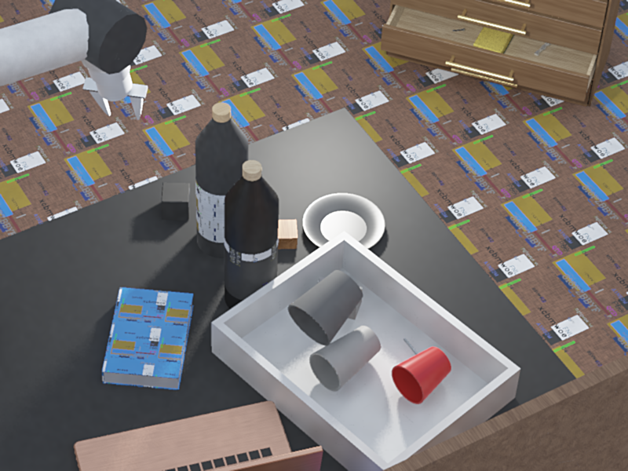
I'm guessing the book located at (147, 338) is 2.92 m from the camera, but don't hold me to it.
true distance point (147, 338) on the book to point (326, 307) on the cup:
0.3 m
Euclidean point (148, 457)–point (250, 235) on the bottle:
0.38 m
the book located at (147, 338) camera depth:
2.93 m
